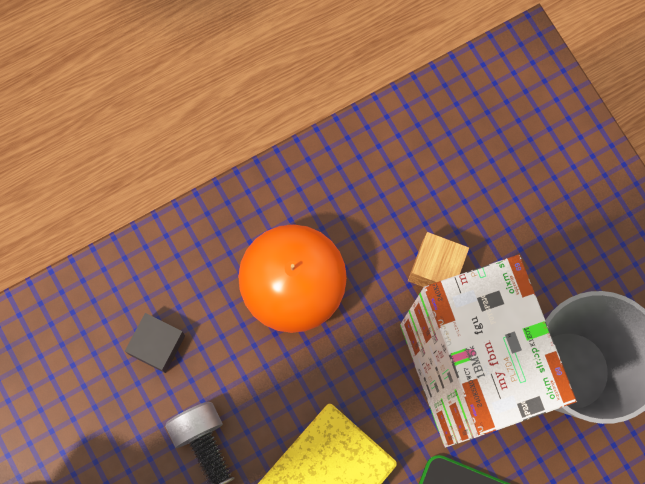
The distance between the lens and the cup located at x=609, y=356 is 0.859 meters.
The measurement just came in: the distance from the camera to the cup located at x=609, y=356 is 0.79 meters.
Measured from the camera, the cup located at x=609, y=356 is 0.79 meters away.
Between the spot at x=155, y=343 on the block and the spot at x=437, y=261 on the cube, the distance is 0.2 meters.
